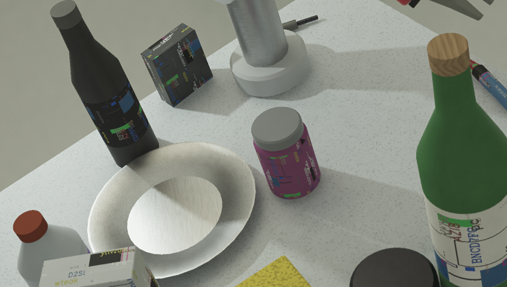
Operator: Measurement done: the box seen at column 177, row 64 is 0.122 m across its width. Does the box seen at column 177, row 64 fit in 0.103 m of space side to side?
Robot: no
